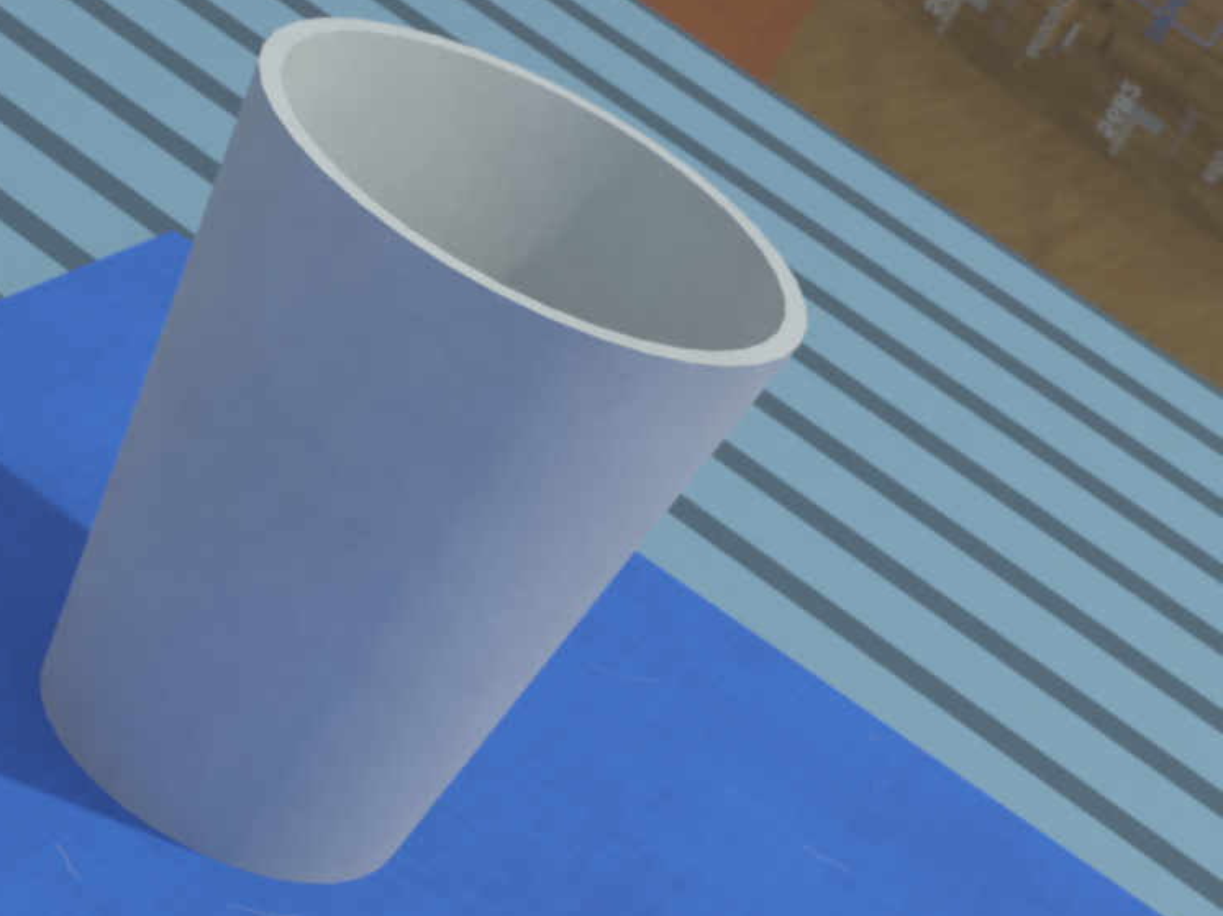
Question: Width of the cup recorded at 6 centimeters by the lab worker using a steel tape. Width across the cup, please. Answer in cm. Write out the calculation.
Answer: Real size = 6.0 cm (as stated)
So the width is 6.0 cm.
